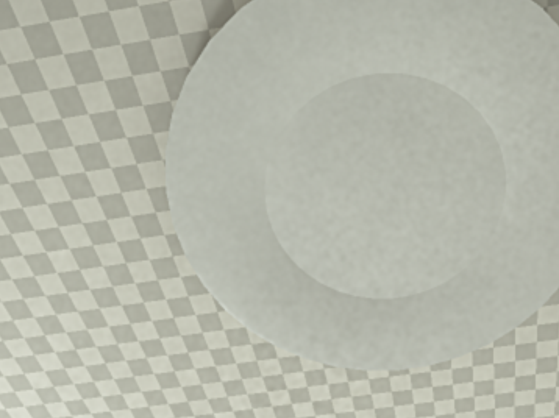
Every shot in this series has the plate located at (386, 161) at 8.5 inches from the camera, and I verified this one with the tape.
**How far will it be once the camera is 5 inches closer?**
3.5 inches

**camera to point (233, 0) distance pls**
8 inches

